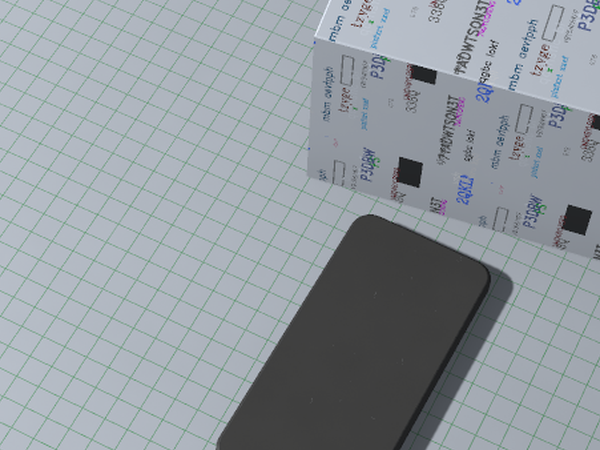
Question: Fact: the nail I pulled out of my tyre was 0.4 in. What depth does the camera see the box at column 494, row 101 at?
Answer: The distance between the lens and the box at column 494, row 101 is 28.9 in.

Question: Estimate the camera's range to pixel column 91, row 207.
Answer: Pixel column 91, row 207 has a depth from the camera of 32.1 in.

